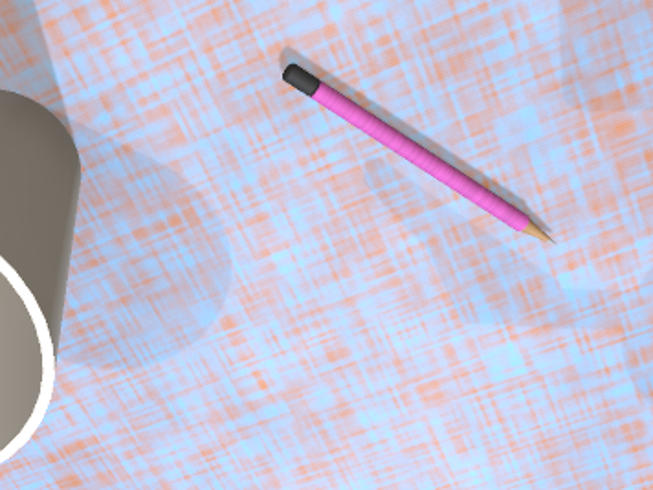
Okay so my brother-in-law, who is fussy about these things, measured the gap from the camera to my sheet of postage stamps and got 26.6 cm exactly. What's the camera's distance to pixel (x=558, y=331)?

35.6 cm, roughly.

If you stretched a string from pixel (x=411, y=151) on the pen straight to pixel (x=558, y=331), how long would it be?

My estimate is 10.6 cm.

